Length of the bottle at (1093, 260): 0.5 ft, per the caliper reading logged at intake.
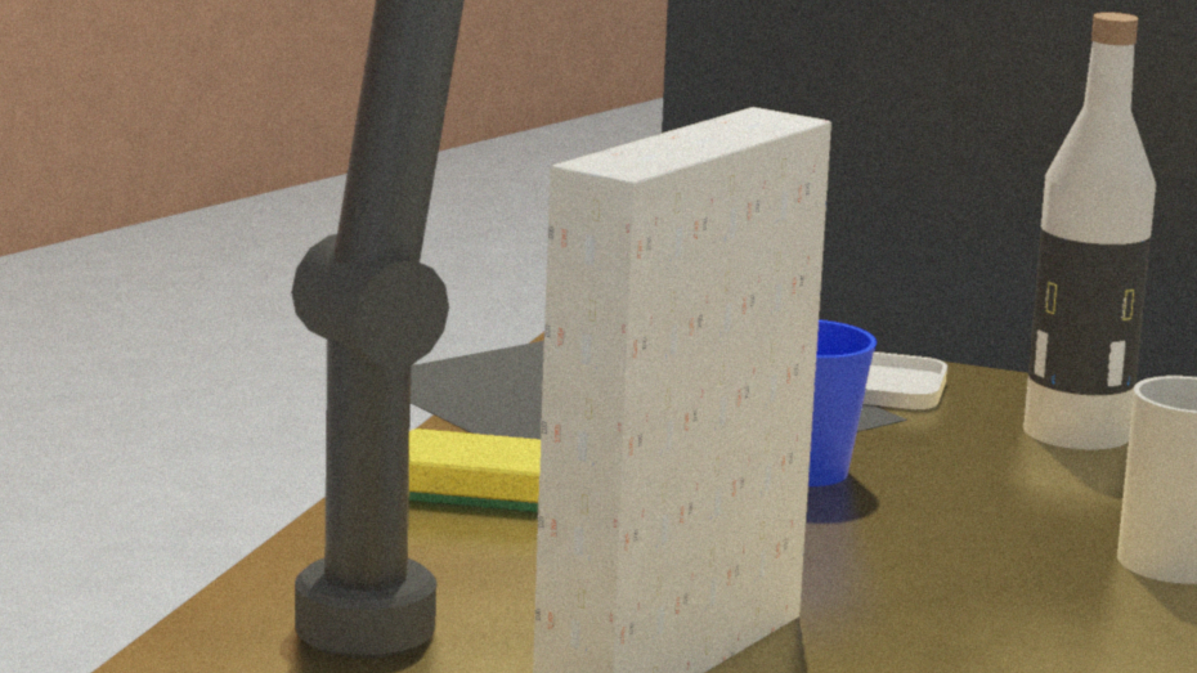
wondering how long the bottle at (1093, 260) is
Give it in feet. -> 0.5
